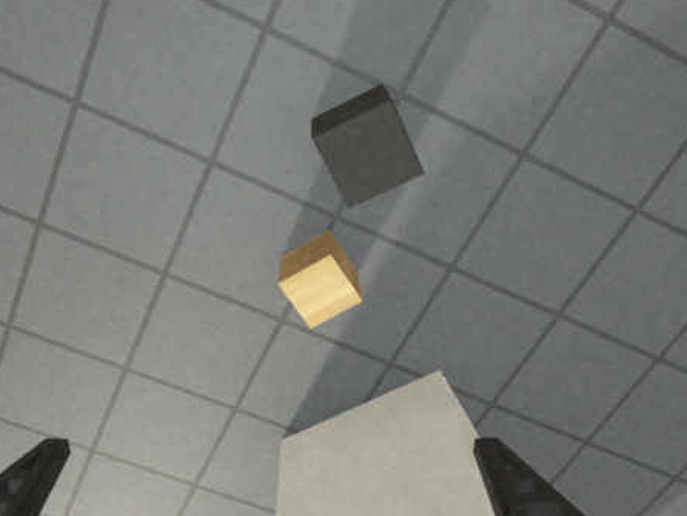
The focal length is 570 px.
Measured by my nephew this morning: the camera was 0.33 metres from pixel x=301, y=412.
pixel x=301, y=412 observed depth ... 0.33 metres
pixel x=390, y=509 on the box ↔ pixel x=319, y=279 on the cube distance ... 0.11 metres
